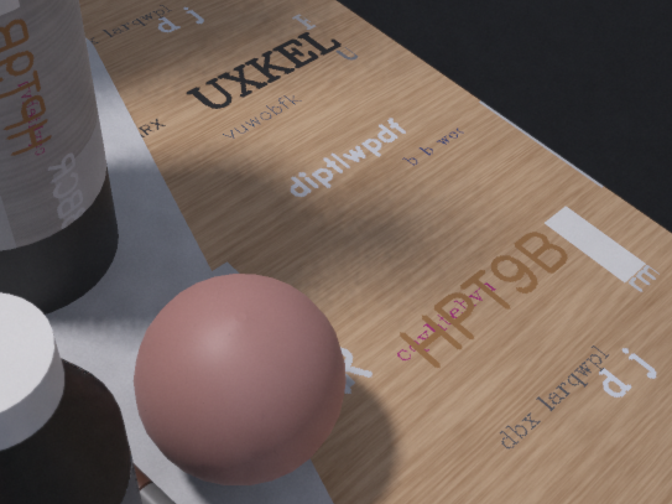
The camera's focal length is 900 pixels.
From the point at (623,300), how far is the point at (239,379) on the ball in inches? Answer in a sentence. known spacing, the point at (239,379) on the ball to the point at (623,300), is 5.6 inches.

I get 5.6 inches.

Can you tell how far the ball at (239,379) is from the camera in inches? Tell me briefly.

Depth: 7.8 inches.

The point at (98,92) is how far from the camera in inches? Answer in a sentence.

It's 12.8 inches away.

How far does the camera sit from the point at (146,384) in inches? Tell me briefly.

8.1 inches from the camera.

